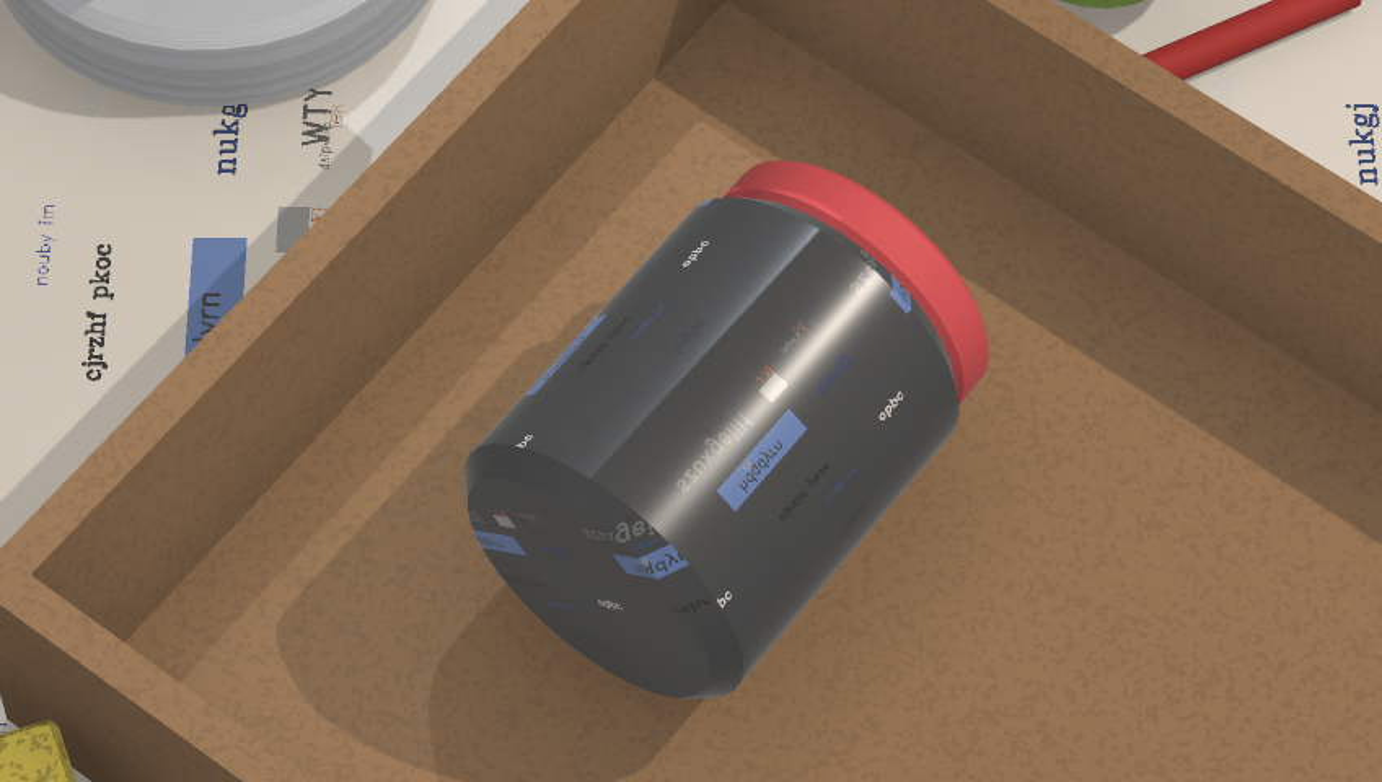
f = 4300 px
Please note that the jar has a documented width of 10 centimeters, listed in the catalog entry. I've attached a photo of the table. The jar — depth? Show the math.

Real span = 10.0 cm (as stated)
Endpoints: (601, 310), (860, 539)
Span in the image = sqrt((860 - 601)^2 + (539 - 310)^2) = 346 px
Depth = focal length * real span / span in the image = 4300 * 10.0 / 346 = 124.3 cm
